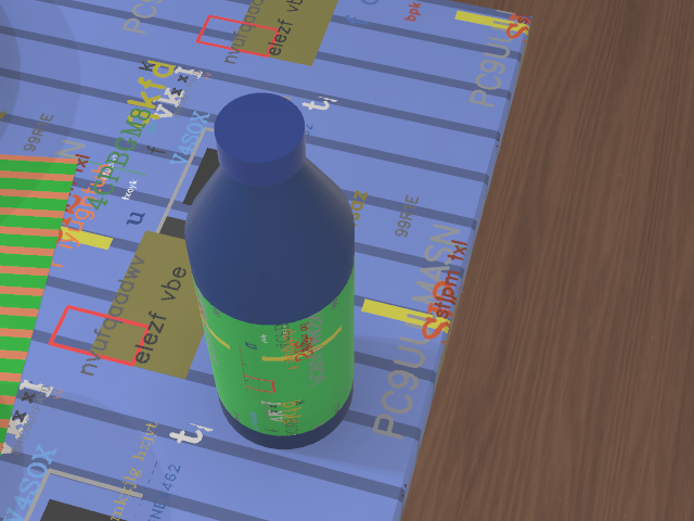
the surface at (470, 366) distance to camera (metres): 1.51
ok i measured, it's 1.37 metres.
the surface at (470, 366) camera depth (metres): 1.37
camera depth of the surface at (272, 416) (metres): 0.44
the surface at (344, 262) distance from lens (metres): 0.38
